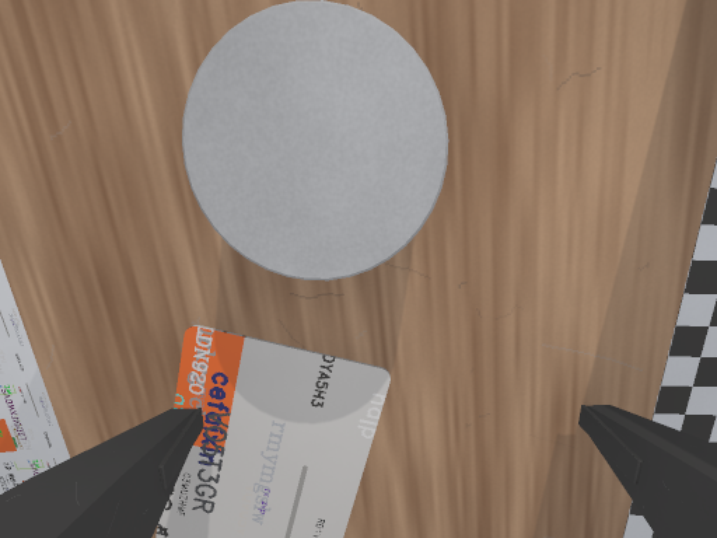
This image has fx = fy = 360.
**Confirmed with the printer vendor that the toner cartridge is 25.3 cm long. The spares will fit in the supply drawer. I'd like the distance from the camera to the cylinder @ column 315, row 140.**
~6 cm.

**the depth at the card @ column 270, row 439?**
~9.8 cm.

